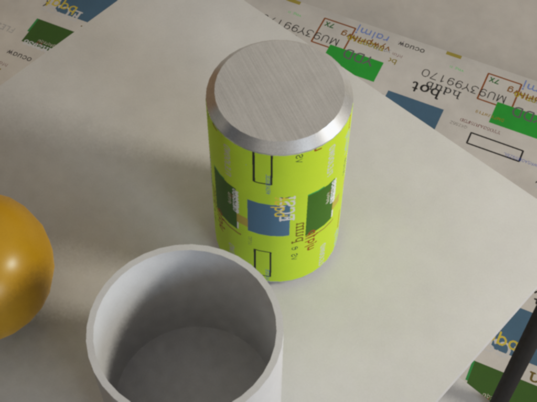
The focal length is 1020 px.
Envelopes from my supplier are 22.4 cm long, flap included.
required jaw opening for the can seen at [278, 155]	6.3 cm.
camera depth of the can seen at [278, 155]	44 cm.
